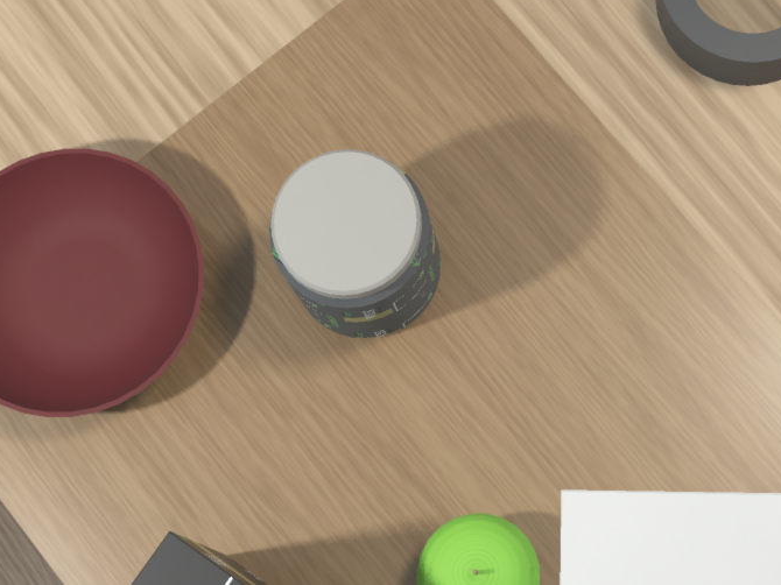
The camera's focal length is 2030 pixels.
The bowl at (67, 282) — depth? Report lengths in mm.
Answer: 1227 mm
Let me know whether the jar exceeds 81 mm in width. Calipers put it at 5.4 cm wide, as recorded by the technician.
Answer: no
